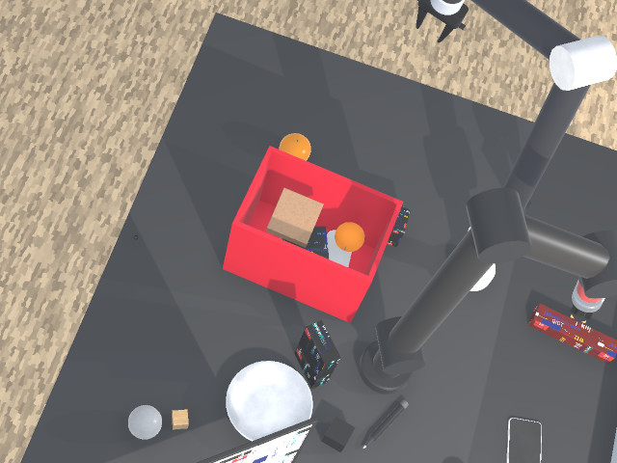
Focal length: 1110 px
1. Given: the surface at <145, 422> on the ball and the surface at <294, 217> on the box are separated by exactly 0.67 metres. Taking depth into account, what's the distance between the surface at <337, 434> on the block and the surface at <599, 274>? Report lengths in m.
0.85 metres
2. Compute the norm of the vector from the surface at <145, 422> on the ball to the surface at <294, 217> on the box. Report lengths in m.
0.67 metres
